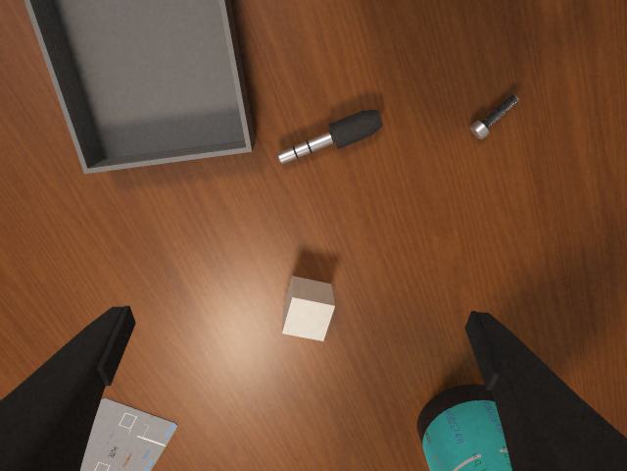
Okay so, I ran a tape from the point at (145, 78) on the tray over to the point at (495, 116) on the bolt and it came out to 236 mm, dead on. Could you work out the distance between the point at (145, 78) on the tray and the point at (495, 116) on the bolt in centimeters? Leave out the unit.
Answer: 23.6
